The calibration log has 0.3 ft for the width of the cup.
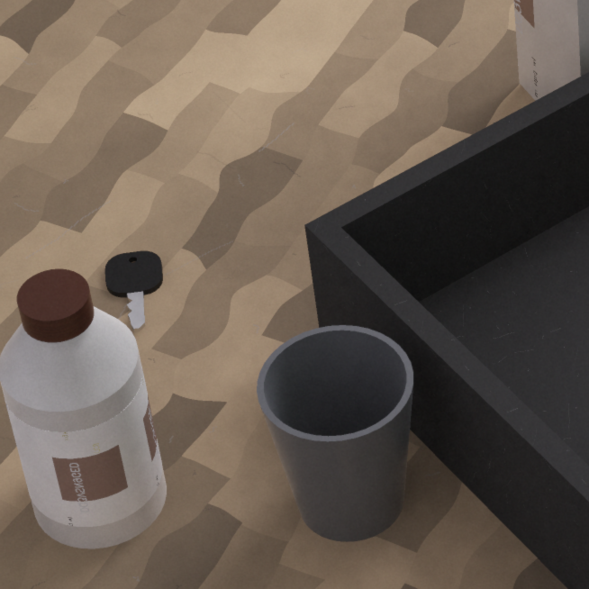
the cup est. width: 0.3 ft
